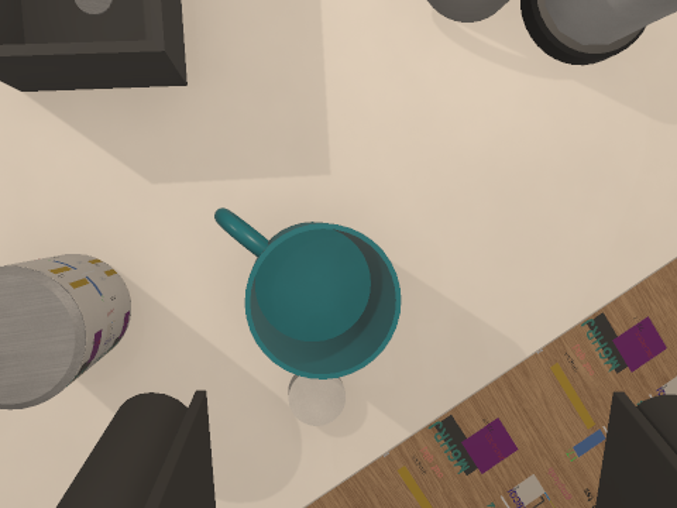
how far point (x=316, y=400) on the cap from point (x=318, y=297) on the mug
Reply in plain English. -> About 71 mm, straight-line.
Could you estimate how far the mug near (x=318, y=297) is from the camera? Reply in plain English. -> 426 mm or so.
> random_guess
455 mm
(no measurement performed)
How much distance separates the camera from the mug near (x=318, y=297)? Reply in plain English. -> I'd estimate 426 mm.
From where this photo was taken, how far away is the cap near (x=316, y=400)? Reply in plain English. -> Depth: 419 mm.
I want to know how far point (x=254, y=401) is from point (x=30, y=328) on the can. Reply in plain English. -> Estimated: 172 mm.
